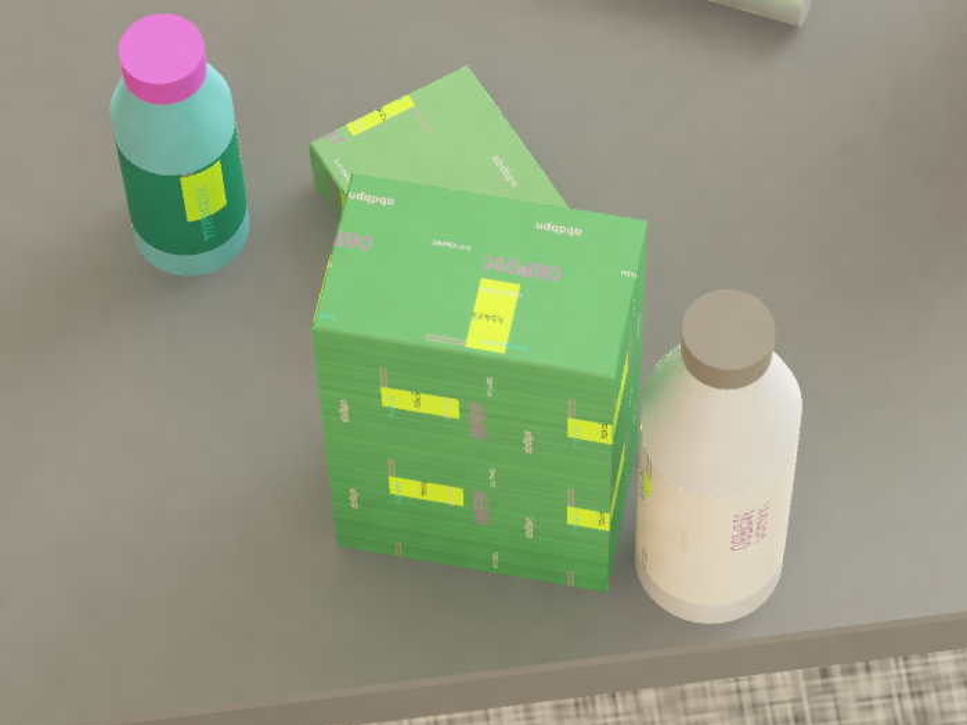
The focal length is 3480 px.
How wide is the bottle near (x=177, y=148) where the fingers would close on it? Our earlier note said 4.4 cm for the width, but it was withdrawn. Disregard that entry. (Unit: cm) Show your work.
Depth ≈ 125.7 cm
Endpoints: (118, 153), (236, 135)
Size in the image = √((236 - 118)² + (153 - 135)²) = 119 px
Actual size = depth × size in the image / focal length = 125.7 × 119 / 3480 = 4.3 cm
